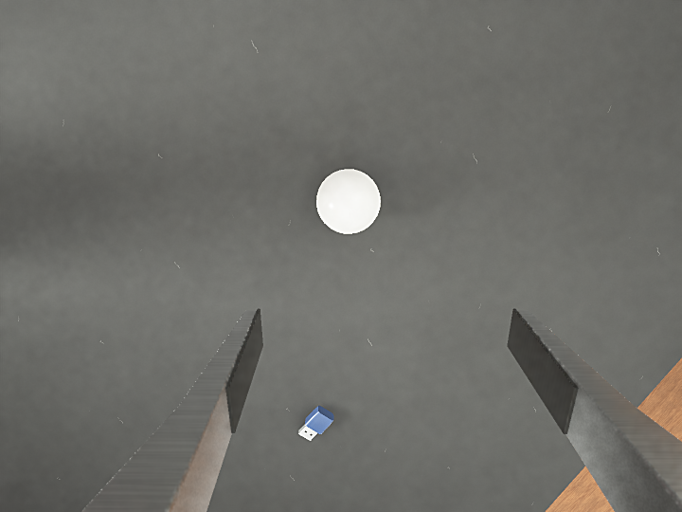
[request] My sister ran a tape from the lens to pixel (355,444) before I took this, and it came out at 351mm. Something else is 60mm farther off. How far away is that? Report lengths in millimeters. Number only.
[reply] 411
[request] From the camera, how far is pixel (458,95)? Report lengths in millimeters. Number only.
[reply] 254
